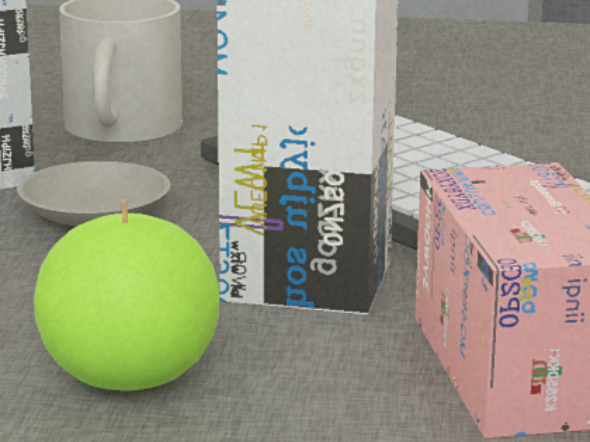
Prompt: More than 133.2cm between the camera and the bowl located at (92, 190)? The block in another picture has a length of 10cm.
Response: No

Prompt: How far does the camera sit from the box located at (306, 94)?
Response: 79cm

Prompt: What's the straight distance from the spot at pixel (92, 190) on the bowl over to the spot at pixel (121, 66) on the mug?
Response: 11.3cm

